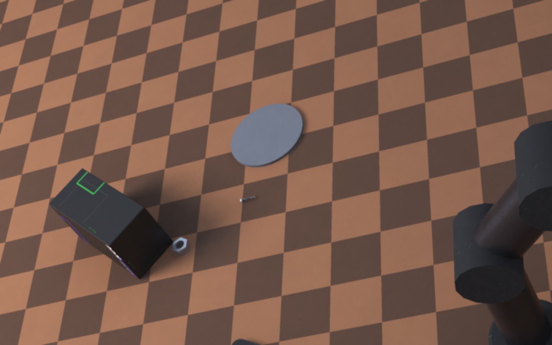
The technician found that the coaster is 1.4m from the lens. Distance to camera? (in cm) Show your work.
Depth = 140.0 cm (from the question)
No estimate is needed, so the answer is 140.0 cm.
